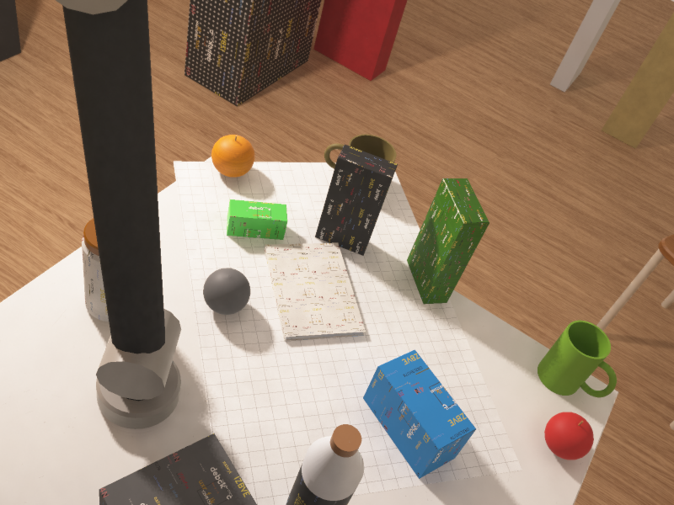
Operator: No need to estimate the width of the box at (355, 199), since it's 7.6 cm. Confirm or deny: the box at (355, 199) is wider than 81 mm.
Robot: no
